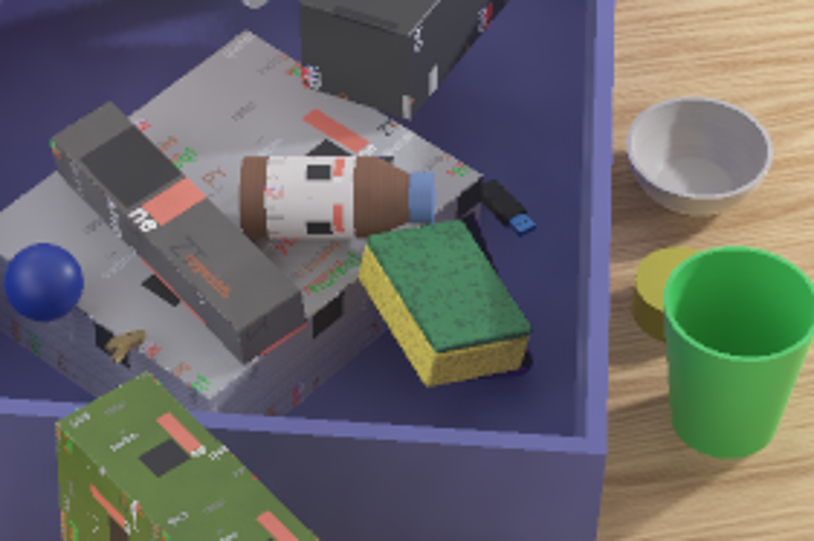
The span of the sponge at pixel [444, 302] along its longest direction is 0.1 meters.
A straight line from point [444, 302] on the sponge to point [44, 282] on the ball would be 0.22 meters long.
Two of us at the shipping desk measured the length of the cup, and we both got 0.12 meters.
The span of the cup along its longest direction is 0.12 meters.
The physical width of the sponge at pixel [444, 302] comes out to 0.07 meters.
